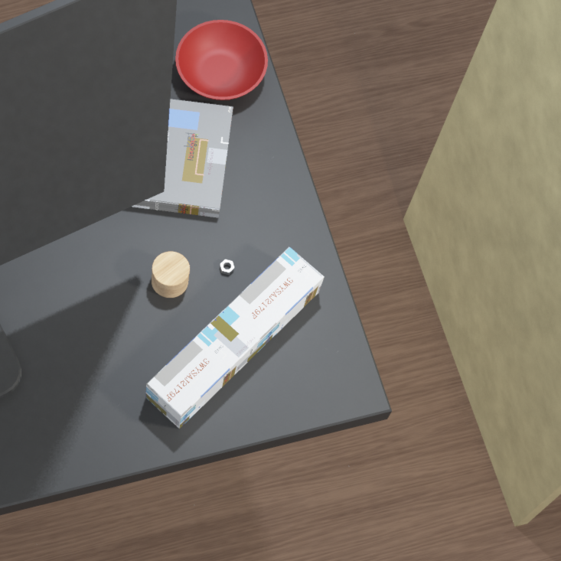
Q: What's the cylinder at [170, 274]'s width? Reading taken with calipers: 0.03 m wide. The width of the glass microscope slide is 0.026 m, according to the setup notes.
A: 0.03 m
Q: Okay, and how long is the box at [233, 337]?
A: 0.17 m
